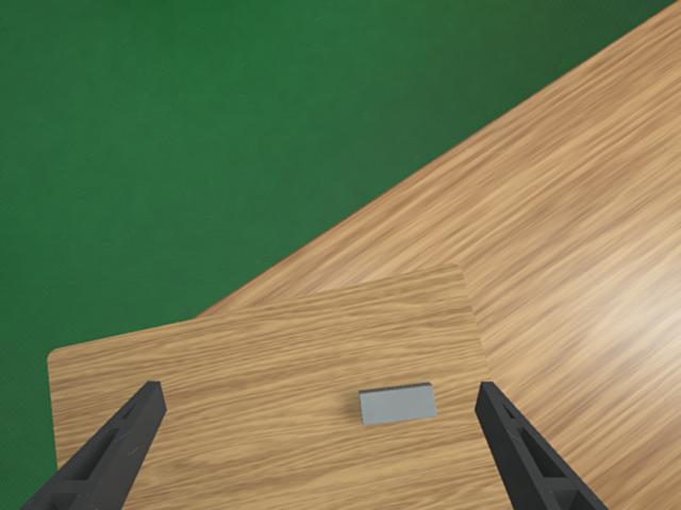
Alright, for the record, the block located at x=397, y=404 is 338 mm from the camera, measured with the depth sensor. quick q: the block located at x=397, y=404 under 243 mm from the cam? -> nope
